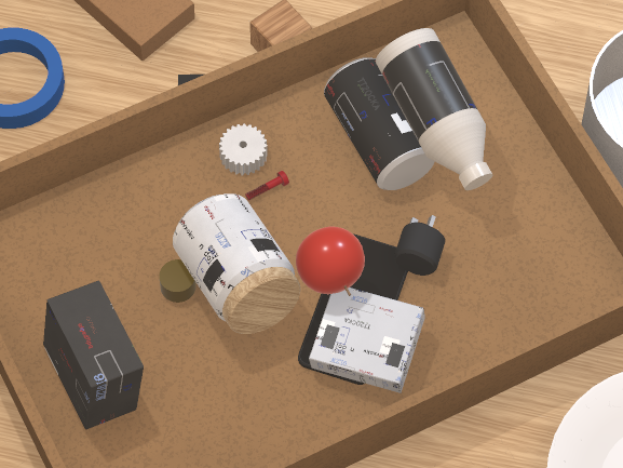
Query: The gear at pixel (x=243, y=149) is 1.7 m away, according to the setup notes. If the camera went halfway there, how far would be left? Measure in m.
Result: 0.85 m
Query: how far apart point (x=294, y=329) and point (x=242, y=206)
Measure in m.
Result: 0.1 m
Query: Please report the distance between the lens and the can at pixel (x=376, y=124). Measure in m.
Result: 1.67 m
